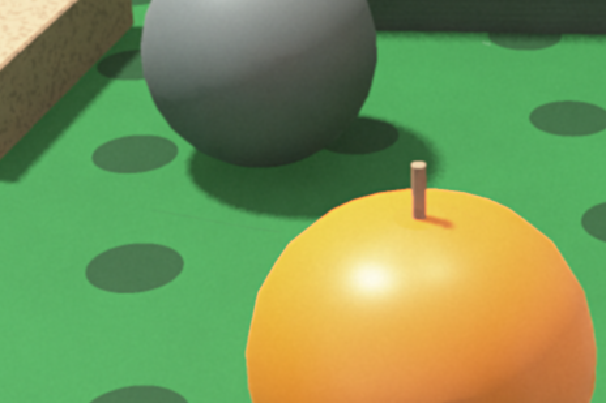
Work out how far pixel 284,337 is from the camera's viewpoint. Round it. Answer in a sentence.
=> Its depth is about 11 in.
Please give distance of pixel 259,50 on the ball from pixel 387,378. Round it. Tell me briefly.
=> About 6 in.
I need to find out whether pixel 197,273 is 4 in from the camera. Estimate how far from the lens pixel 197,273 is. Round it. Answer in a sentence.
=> It's 15 in away.
